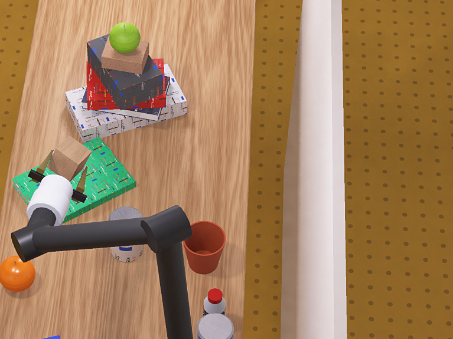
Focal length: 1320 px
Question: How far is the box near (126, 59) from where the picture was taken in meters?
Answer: About 2.92 m

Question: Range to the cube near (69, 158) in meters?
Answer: About 2.6 m

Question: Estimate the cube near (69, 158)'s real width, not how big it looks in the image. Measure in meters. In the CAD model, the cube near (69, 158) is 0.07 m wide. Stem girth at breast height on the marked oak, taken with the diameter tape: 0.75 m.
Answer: 0.07 m

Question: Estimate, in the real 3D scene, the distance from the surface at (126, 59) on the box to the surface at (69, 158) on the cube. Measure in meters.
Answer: About 0.45 m

